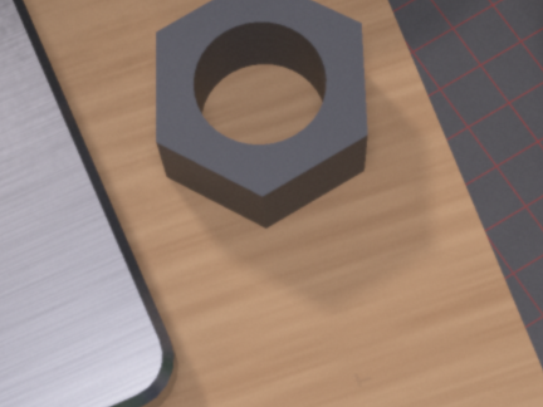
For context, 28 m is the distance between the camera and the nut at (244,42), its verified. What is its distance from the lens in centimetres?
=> That 28 m doesn't fit this picture. I'd estimate 28.1 centimeters.
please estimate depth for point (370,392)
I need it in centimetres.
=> ~27.2 centimeters
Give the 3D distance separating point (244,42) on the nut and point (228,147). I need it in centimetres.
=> ~2.6 centimeters
